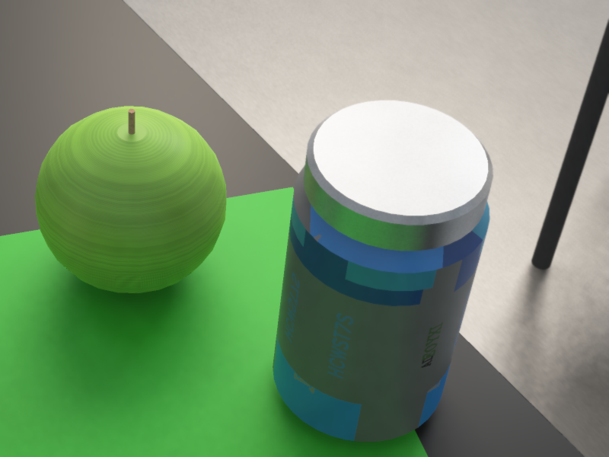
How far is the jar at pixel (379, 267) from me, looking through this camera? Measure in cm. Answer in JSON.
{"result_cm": 37.3}
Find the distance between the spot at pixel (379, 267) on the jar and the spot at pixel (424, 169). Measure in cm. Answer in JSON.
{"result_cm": 3.4}
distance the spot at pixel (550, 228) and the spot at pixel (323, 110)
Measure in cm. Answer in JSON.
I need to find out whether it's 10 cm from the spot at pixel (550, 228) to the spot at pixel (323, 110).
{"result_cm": 44.5}
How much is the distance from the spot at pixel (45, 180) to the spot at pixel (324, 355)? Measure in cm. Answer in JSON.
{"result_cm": 12.7}
